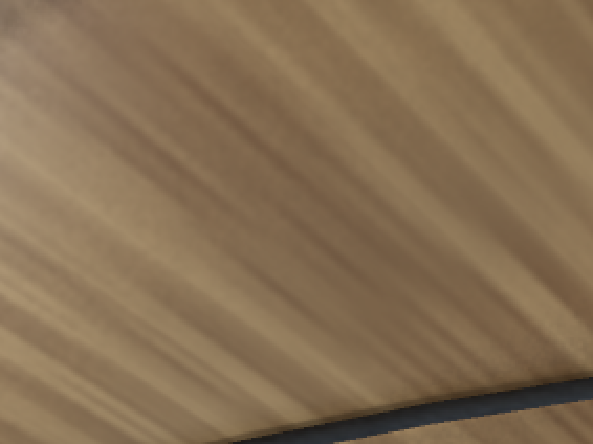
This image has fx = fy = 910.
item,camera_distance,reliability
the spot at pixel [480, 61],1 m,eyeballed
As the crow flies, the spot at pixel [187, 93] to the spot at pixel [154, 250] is 0.02 m.
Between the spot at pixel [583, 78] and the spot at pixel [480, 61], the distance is 0.01 m.
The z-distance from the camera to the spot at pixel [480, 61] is 0.1 m.
